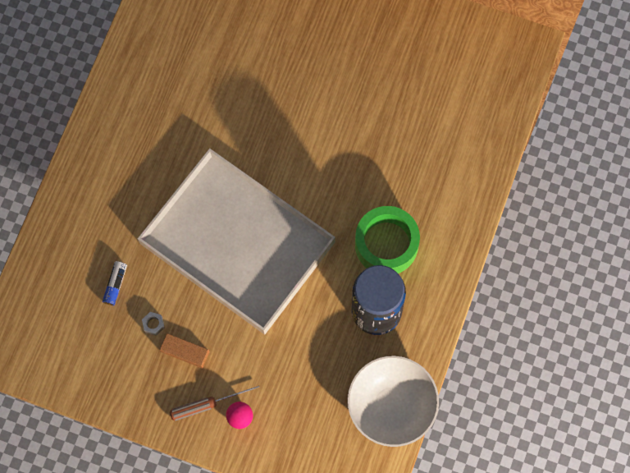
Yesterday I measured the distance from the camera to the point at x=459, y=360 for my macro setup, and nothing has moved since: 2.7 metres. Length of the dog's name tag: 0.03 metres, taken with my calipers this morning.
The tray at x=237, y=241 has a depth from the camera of 2.17 metres.
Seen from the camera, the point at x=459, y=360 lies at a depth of 2.7 metres.
